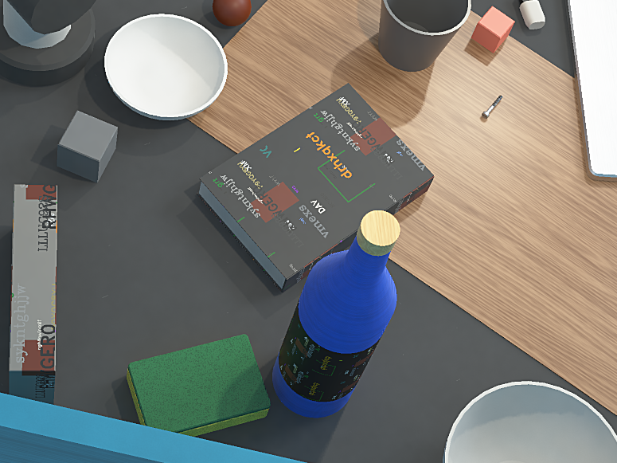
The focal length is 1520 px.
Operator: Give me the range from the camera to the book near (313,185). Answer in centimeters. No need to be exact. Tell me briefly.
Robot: Roughly 146 cm from the viewpoint.
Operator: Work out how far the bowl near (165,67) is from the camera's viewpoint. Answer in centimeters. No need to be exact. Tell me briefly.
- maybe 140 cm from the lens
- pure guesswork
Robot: Close to 152 cm.
